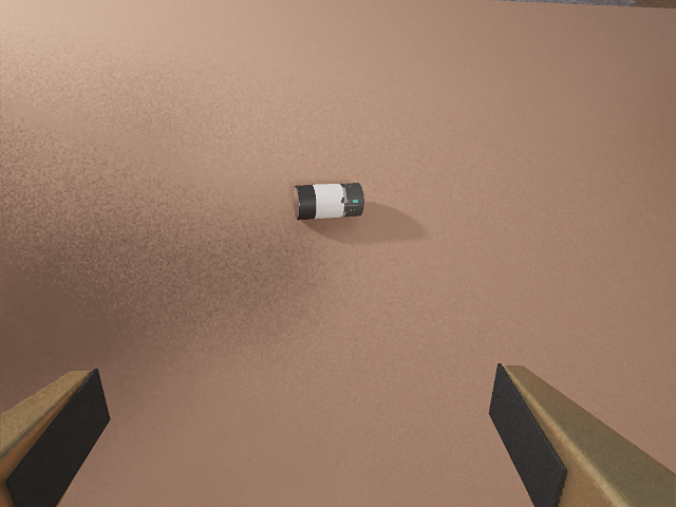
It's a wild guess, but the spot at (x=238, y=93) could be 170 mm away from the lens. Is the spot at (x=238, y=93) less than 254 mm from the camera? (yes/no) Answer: no
